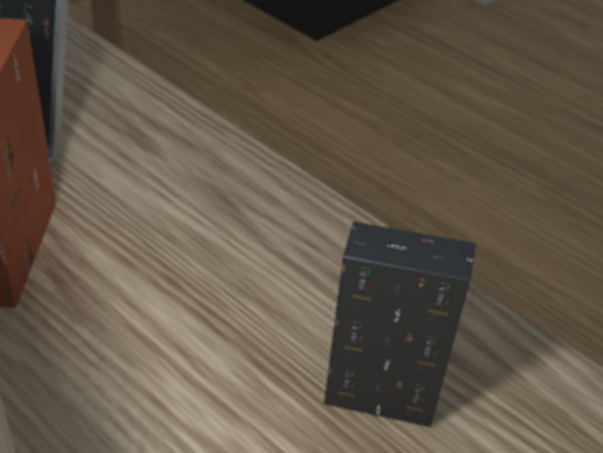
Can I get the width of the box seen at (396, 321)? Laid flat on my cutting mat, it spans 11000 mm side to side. It looks closer to 89 mm, so I'd double-check that 11000 mm.
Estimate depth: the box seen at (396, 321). ~722 mm
